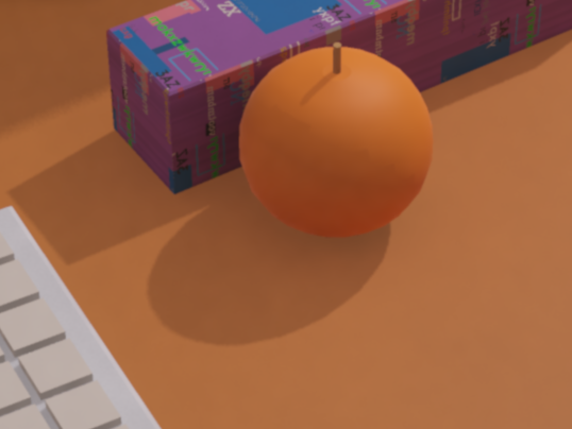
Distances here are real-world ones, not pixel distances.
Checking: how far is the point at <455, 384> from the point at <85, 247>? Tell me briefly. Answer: Roughly 12.7 centimeters.
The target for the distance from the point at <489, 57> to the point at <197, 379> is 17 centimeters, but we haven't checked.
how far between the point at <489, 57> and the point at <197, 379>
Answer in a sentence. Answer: It comes to 17.8 centimeters.
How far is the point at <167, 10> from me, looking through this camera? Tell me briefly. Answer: Roughly 67.1 centimeters.
